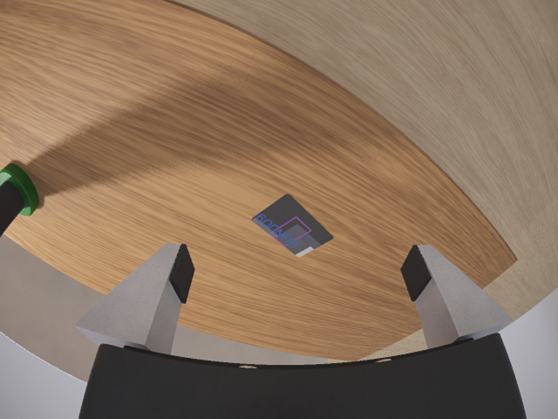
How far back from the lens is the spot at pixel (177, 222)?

Roughly 28.3cm.

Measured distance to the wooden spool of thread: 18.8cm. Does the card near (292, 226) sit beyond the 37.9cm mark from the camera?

No.

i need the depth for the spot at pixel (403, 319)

Roughly 45.2cm.

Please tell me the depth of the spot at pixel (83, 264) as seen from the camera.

Roughly 35.8cm.

